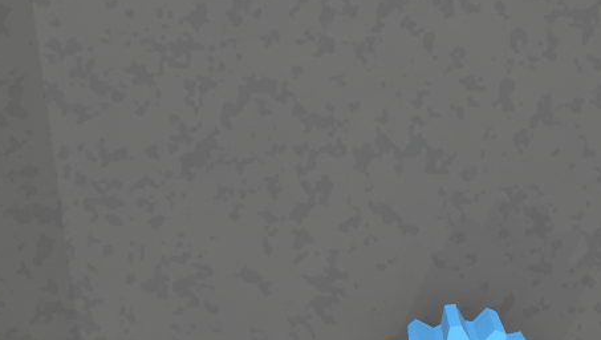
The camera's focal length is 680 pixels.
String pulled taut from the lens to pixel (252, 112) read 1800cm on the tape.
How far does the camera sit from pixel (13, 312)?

24.2cm.

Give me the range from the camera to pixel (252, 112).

That 1800cm doesn't fit this picture. I'd estimate 22.1cm.

